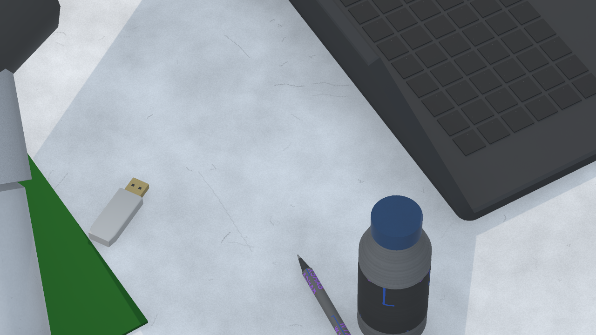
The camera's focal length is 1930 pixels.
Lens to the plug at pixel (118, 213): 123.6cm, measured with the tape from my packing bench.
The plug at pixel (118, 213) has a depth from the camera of 123.6cm.
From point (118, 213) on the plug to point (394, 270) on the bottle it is 20.9cm.
